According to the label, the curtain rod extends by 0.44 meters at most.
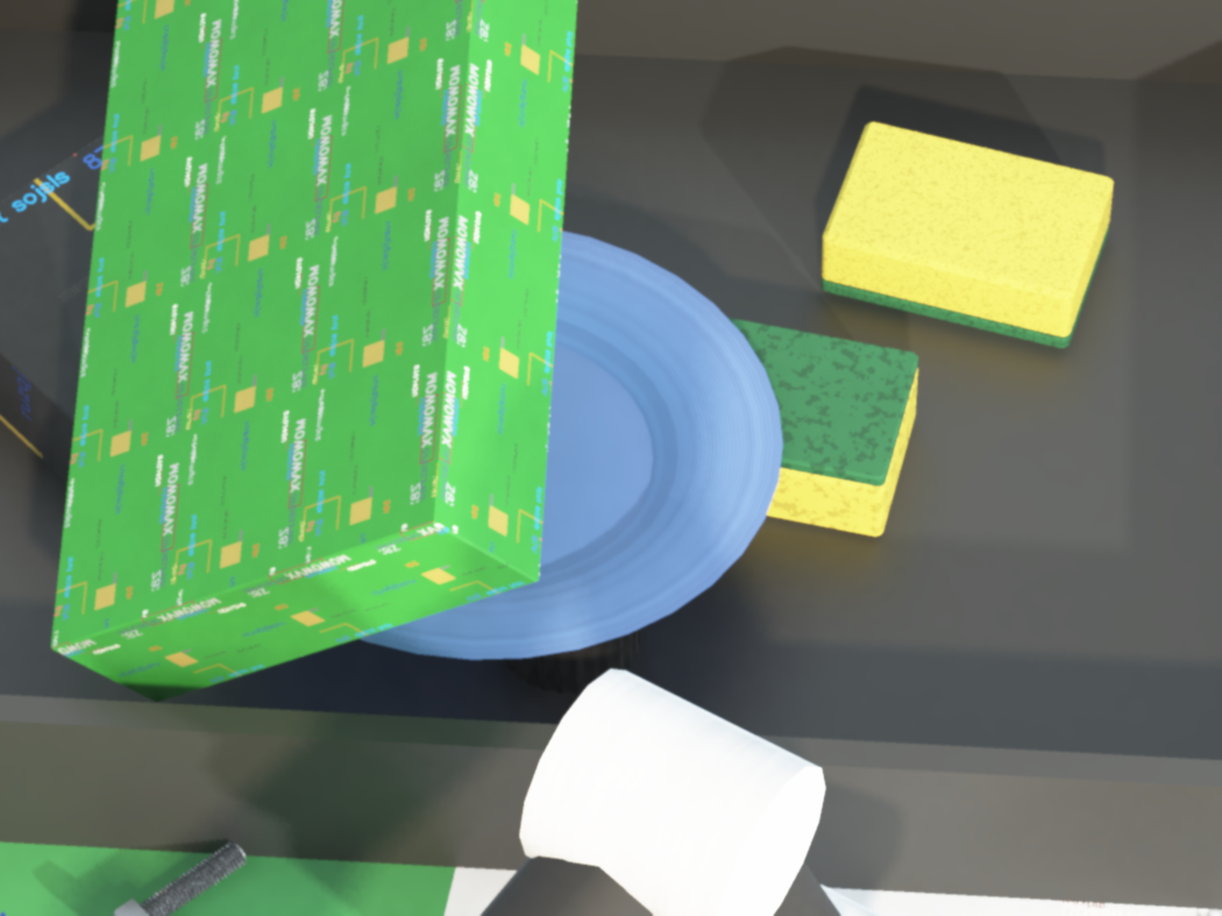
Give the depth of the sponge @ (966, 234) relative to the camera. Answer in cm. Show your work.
Actual span ≈ 10.1 cm
Edges: (836, 202), (1095, 265)
Apparent span = sqrt((1095 - 836)^2 + (265 - 202)^2) = 267 px
Focal length ≈ 6220 px
Distance = focal length * actual span / apparent span = 6220 * 10.1 / 267 = 235.3 cm
